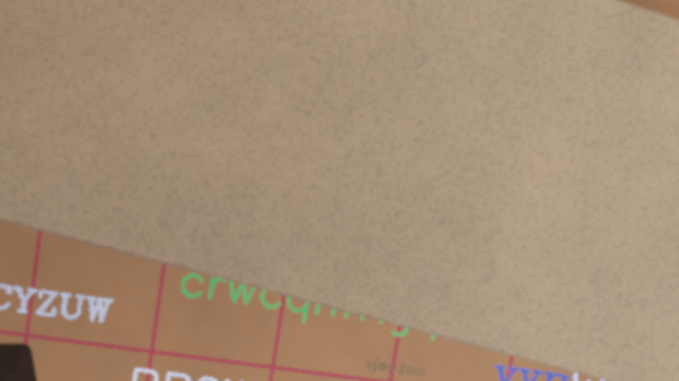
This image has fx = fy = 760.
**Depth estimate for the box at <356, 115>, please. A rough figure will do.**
Roughly 20 cm.

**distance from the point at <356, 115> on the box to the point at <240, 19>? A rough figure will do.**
Roughly 4 cm.

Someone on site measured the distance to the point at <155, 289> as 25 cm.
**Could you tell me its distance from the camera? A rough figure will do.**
25 cm.

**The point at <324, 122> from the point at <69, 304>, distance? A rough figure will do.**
Roughly 11 cm.

